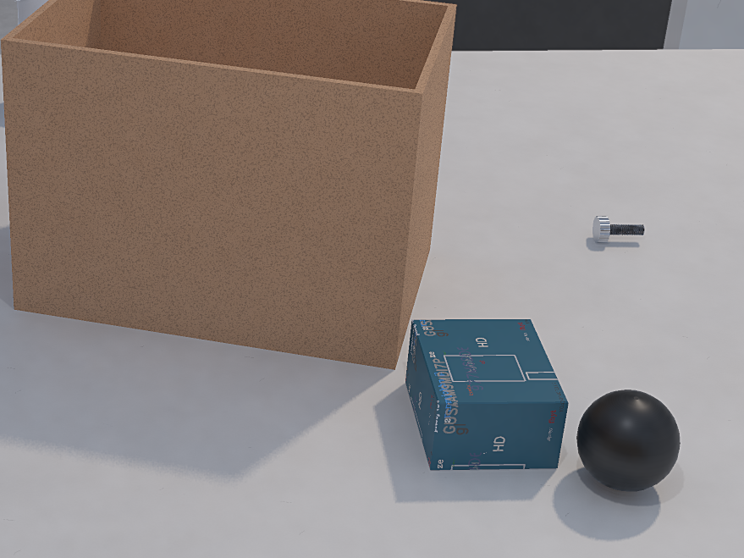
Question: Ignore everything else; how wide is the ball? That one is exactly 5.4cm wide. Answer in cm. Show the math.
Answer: Actual size ≈ 5.4 cm (your figure)
So the width is 5.4 cm.
